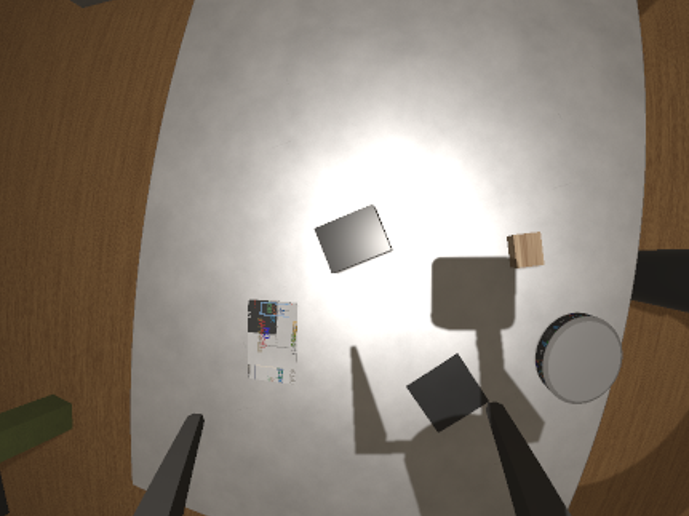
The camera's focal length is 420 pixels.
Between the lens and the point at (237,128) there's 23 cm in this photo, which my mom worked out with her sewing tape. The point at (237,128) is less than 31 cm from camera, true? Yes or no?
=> yes
